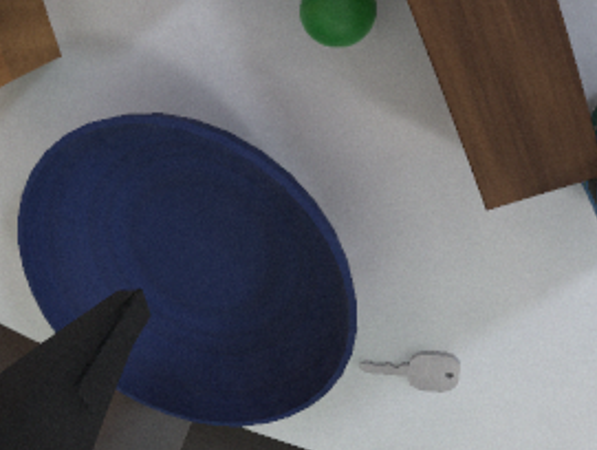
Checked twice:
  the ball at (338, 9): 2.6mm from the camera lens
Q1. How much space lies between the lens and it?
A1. That 2.6mm doesn't fit this picture. I'd estimate 169mm.

